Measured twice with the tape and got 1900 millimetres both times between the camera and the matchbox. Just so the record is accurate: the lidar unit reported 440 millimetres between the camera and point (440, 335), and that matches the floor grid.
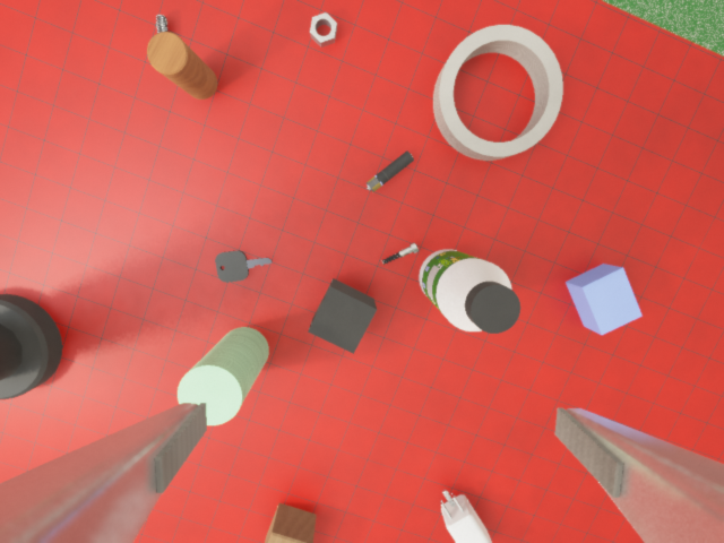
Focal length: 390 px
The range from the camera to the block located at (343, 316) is 382 millimetres.
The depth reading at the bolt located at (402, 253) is 416 millimetres.
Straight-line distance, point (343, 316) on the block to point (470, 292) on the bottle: 134 millimetres.
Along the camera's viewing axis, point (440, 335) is 440 millimetres out.
